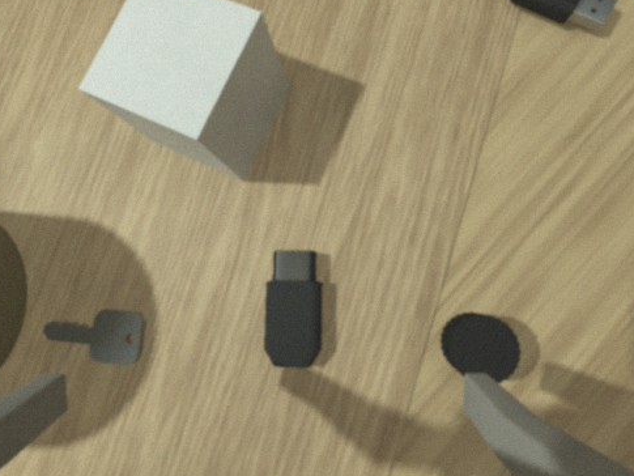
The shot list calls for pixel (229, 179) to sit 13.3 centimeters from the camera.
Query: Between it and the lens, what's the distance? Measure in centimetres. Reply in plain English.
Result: Approximately 15.9 centimeters.
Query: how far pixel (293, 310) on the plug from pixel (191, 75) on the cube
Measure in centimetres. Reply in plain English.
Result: Looks like 8.4 centimeters.
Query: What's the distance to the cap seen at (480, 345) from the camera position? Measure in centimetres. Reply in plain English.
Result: 12.3 centimeters or so.
